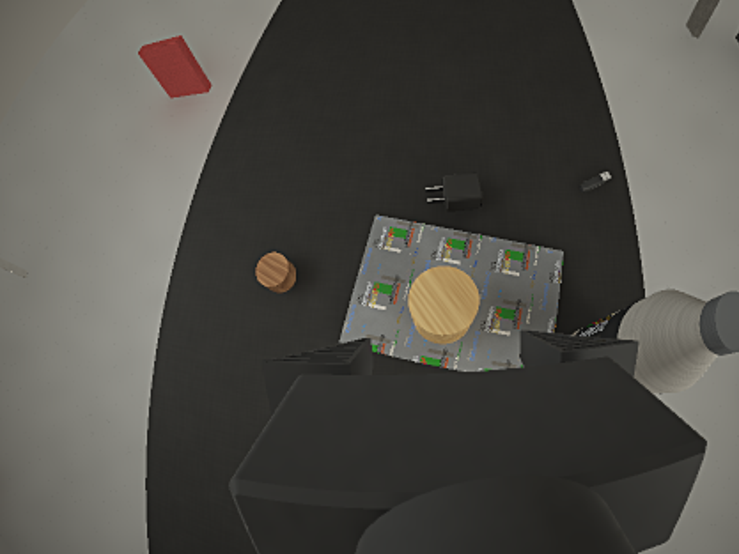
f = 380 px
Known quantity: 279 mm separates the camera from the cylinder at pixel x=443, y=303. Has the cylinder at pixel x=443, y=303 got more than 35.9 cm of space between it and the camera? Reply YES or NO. NO
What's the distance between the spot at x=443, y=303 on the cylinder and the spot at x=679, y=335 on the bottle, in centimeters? 16.7 cm
